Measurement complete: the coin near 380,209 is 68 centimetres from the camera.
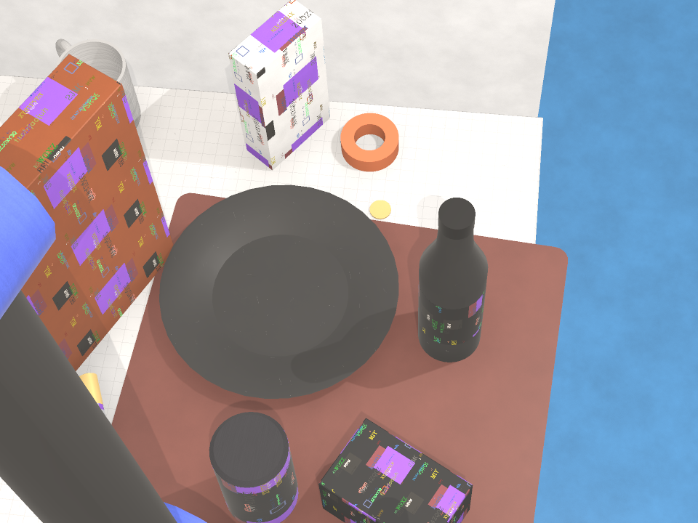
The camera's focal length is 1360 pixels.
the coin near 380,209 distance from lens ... 68 centimetres
